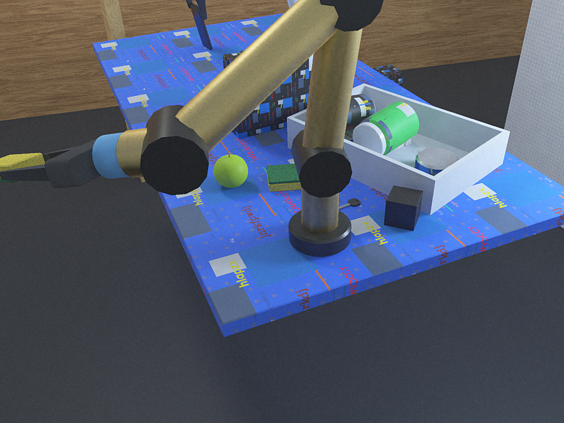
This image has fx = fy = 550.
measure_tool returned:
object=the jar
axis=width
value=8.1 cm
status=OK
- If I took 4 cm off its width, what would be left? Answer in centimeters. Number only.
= 4.1
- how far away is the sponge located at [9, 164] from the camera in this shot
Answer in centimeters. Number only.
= 79.2
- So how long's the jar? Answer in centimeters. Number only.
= 13.3
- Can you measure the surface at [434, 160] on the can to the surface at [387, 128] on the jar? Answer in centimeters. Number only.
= 11.3
